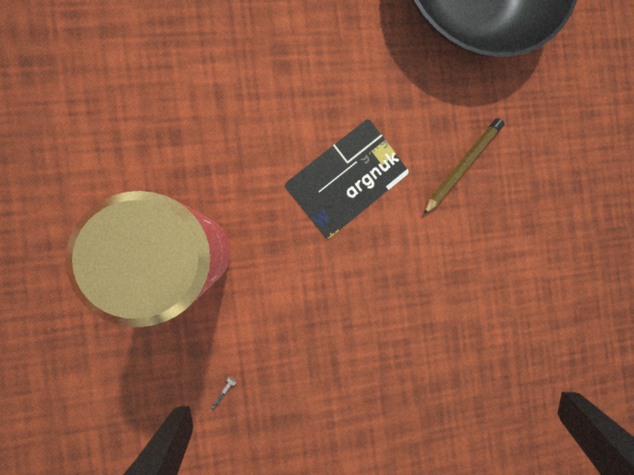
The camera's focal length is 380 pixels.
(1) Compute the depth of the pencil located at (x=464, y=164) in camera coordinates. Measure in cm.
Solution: 30.2 cm.
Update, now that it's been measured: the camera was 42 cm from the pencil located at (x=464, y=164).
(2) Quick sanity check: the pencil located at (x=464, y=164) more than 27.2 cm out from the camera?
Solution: Yes.
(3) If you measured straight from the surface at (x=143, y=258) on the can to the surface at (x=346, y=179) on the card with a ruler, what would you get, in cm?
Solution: 25.3 cm.
